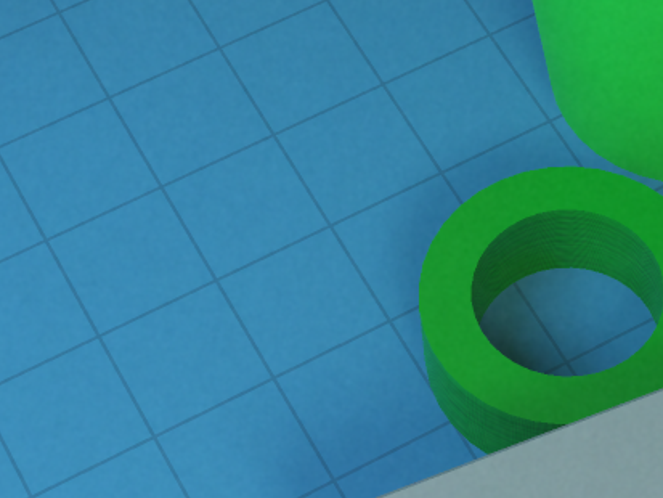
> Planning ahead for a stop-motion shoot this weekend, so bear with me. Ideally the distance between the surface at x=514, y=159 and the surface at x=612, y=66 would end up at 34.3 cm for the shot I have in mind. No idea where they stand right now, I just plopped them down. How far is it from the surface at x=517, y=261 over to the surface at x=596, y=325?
About 1.8 cm.
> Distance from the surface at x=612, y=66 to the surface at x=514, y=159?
About 4 cm.
